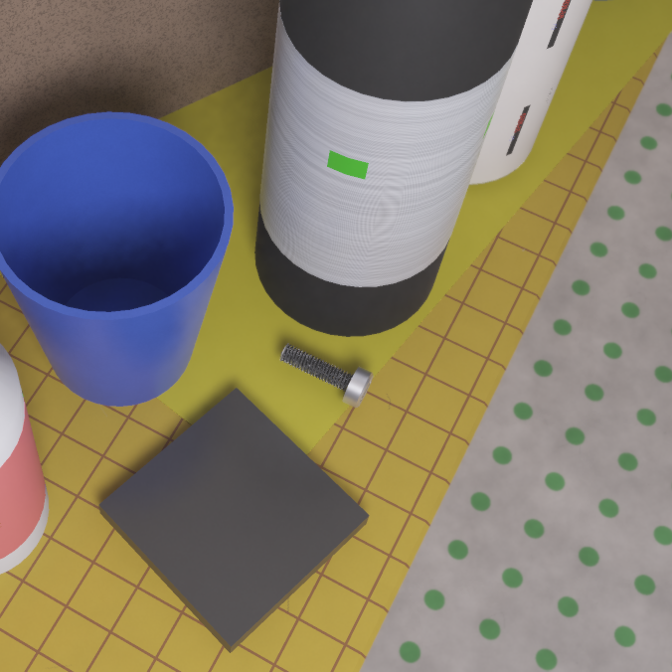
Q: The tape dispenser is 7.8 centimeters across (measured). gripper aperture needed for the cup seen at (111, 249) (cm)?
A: The span of the cup seen at (111, 249) from edge to edge is 8.1 centimeters.
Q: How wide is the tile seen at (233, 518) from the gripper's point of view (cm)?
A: The width across the tile seen at (233, 518) works out to 7.1 centimeters.
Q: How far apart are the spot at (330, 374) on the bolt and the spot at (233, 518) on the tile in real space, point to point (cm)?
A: Straight-line distance, the spot at (330, 374) on the bolt to the spot at (233, 518) on the tile: 6.9 centimeters.
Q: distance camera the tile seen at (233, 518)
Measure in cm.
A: In camera coordinates, the tile seen at (233, 518) has a depth of 45.2 centimeters.
